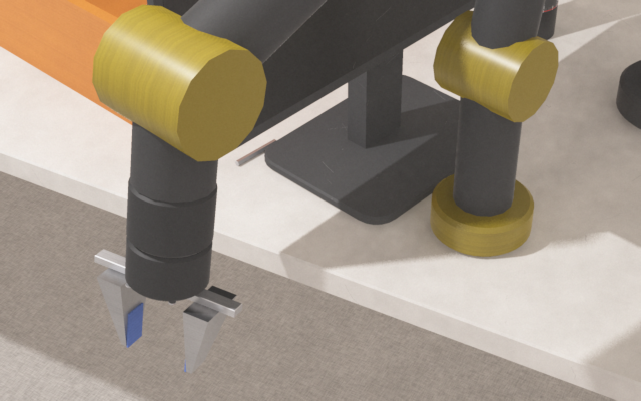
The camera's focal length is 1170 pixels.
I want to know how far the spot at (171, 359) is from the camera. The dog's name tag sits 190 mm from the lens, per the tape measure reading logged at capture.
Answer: Roughly 1863 mm.
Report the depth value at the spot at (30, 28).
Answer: Roughly 1311 mm.
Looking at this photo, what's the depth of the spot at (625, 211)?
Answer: Roughly 1132 mm.
